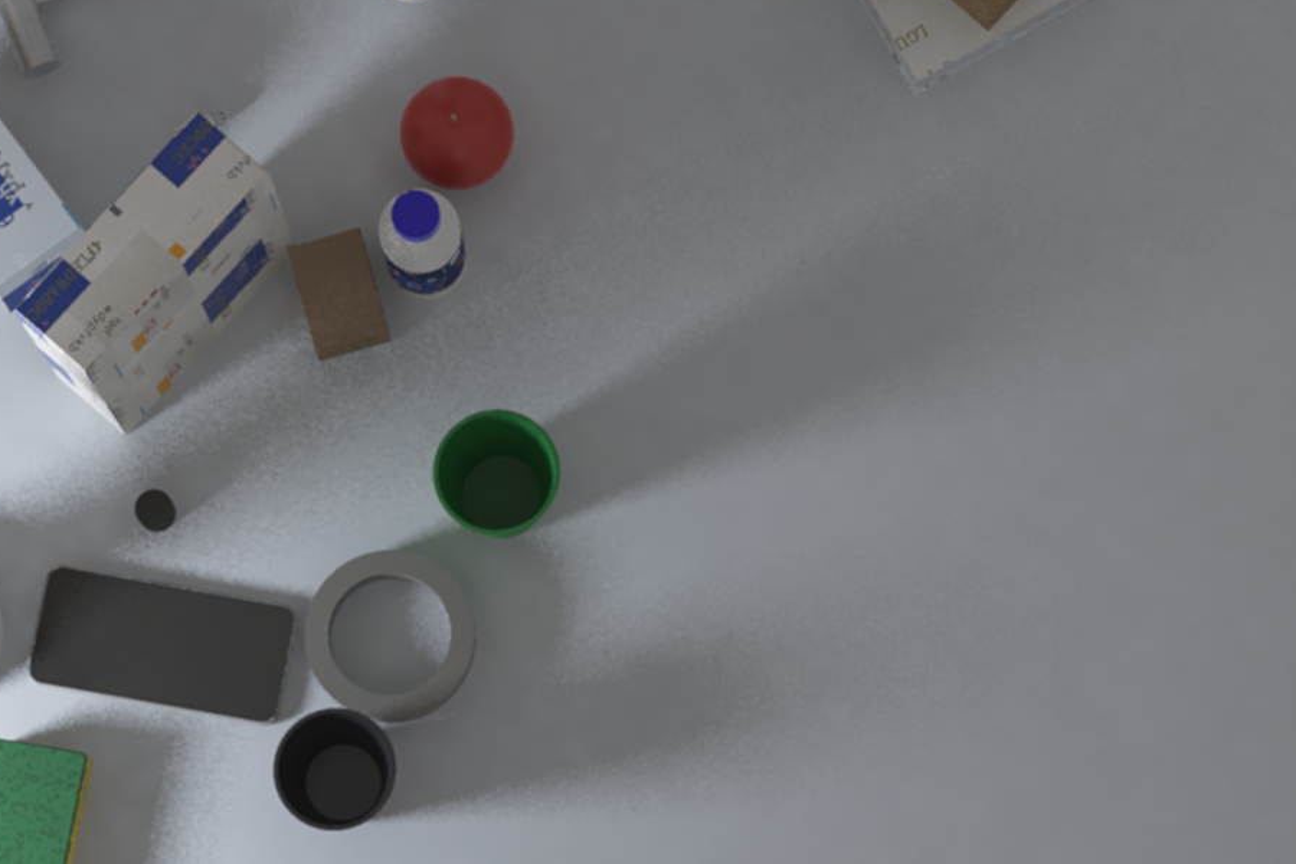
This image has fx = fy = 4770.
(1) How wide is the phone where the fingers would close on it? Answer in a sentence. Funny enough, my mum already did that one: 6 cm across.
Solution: The true width of the phone is 6 cm.
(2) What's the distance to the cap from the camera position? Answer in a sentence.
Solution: The cap has a depth from the camera of 235 cm.
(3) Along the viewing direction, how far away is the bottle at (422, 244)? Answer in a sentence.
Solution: Relative to the camera, the bottle at (422, 244) sits at a depth of 231 cm.
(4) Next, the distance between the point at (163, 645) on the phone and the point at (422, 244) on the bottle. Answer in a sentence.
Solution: As the crow flies, the point at (163, 645) on the phone to the point at (422, 244) on the bottle is 24 cm.
